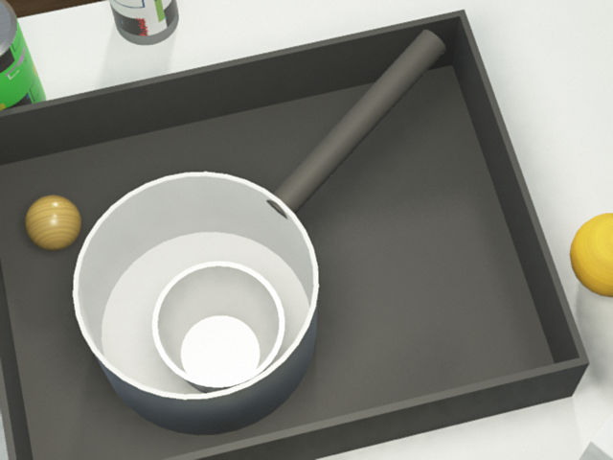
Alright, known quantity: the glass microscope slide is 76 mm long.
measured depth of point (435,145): 1084 mm
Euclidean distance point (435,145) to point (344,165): 75 mm
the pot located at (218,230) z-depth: 1047 mm
